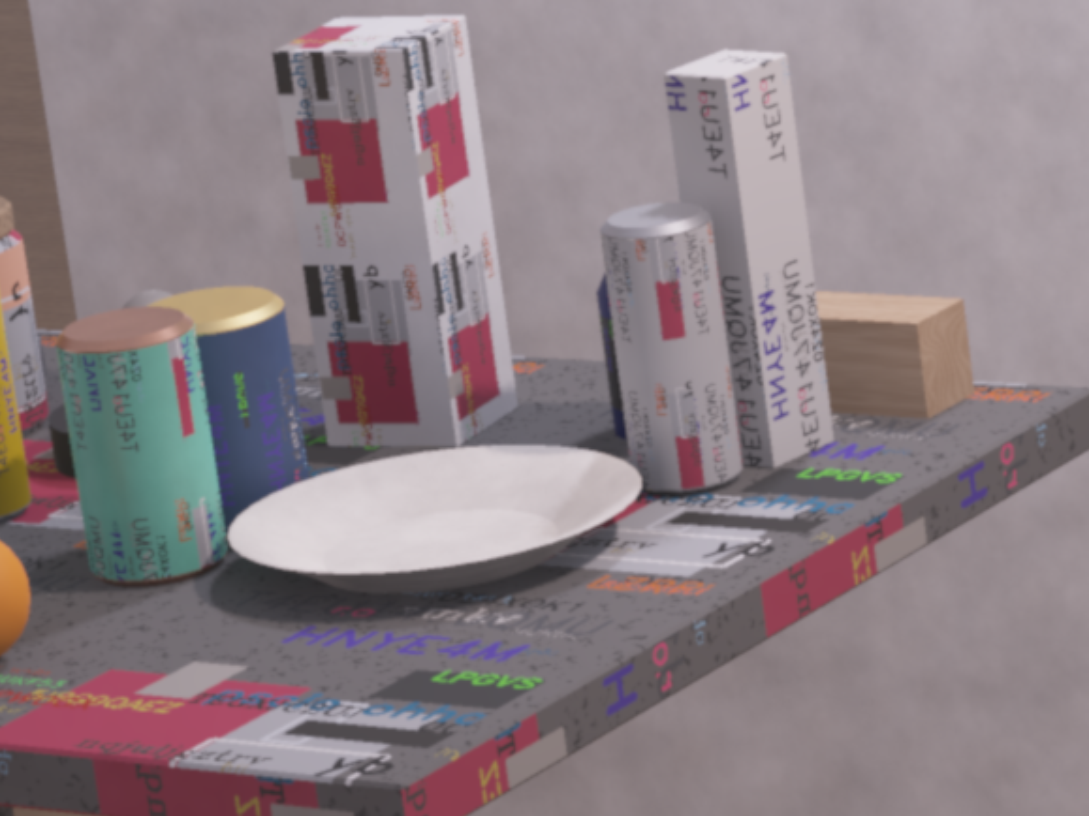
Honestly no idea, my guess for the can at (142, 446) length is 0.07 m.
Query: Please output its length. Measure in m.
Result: 0.13
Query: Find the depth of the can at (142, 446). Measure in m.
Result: 3.16
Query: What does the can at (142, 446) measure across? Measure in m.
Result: 0.06
